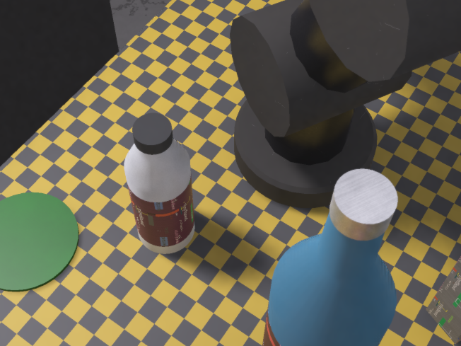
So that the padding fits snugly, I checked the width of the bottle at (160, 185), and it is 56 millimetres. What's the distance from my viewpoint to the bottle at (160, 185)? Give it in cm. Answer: 59.2
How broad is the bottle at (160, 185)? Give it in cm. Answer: 5.6
